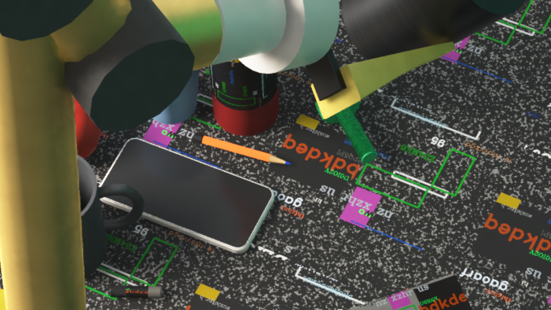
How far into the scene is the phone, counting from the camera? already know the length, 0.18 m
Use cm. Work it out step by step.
Physical span ≈ 18.0 cm (given)
Endpoints: (111, 166), (261, 223)
Apparent span = √((261 − 111)² + (223 − 166)²) = 160 px
Focal length ≈ 2050 px
Distance from the camera = focal length × physical span ÷ apparent span = 2050 × 18.0 ÷ 160 = 230.6 cm
